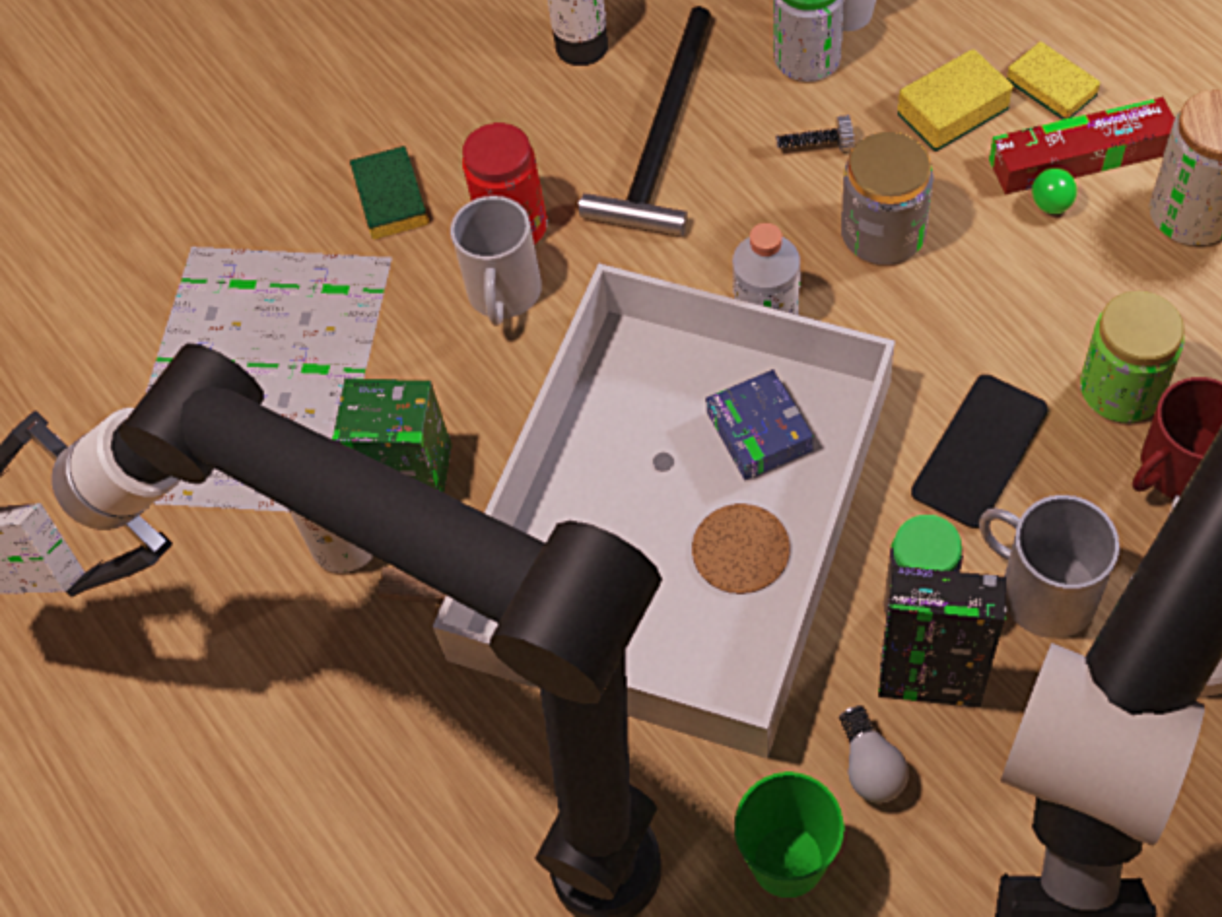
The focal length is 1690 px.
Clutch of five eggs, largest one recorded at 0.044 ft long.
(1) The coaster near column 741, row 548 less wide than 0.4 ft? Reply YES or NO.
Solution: YES
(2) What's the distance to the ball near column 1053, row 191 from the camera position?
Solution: Approximately 5.7 ft
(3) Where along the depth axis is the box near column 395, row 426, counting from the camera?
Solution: Approximately 4.9 ft
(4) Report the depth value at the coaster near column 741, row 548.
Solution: Approximately 5.1 ft
